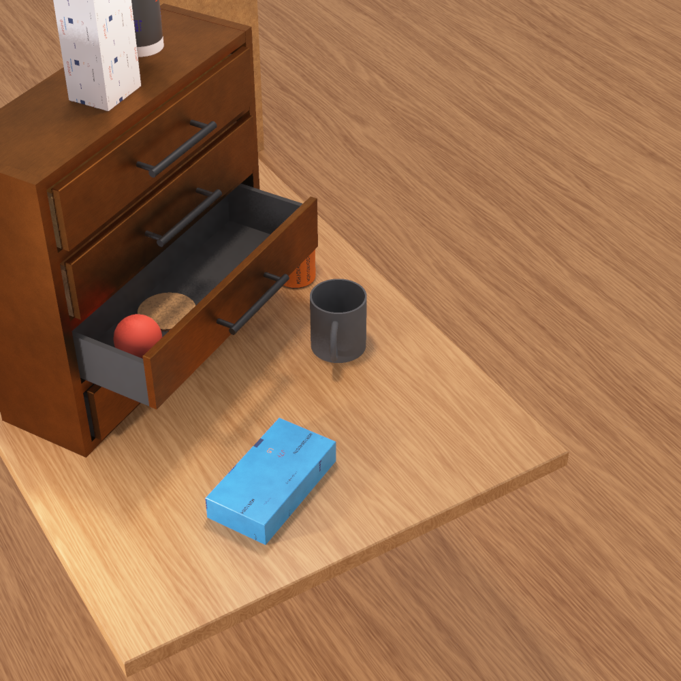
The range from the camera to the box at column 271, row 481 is 1.71m.
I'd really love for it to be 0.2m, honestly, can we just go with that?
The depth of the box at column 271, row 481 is 1.71m.
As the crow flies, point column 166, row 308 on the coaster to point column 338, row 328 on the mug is 0.26m.
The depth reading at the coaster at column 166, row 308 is 1.84m.
